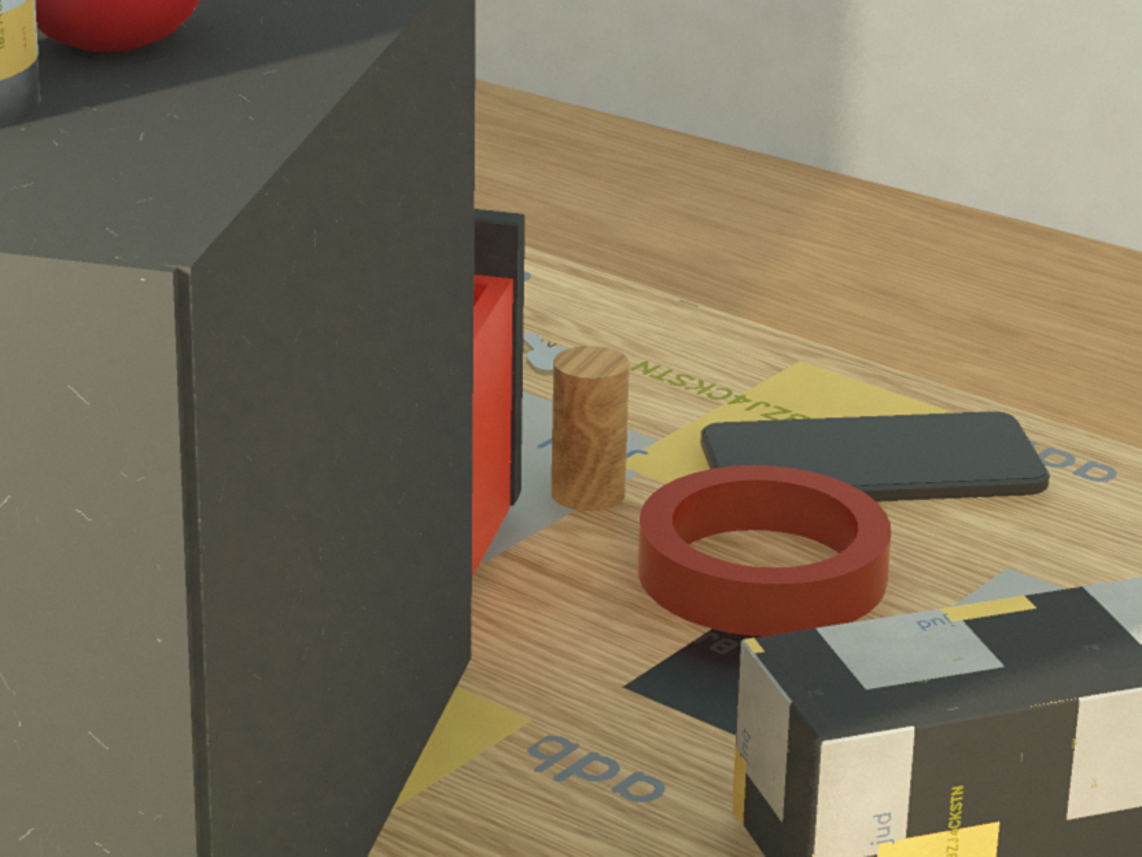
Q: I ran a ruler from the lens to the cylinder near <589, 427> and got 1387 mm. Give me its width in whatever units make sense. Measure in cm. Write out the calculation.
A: Depth = 138.7 cm, as given
Opposite edges: (552, 427), (626, 429)
Size in the image = √((626 - 552)² + (429 - 427)²) = 74 px
Focal length ≈ 3010 px
Physical size = depth × size in the image / focal length = 138.7 × 74 / 3010 = 3.4 cm
